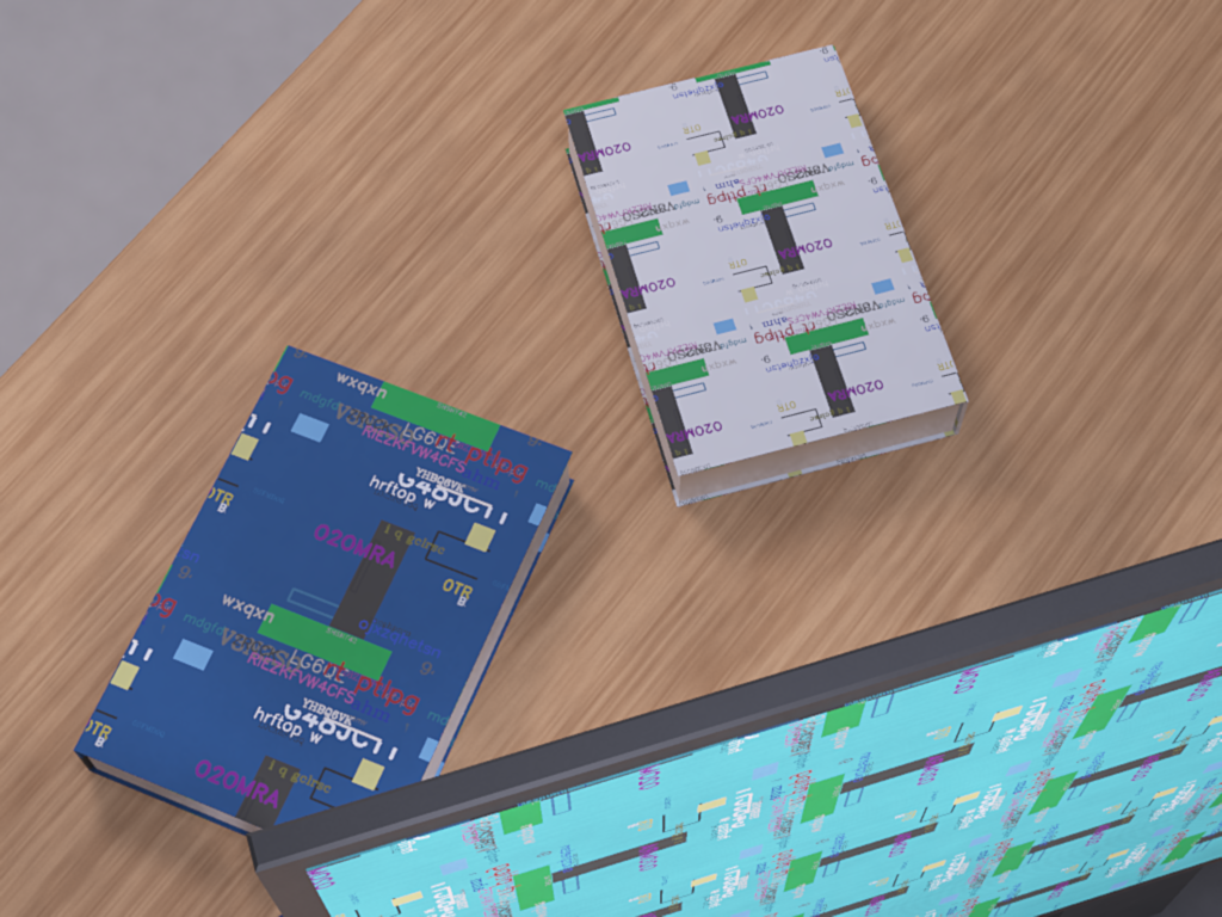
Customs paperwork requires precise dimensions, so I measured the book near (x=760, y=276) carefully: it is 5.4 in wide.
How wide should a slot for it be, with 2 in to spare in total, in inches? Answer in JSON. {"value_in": 7.4}
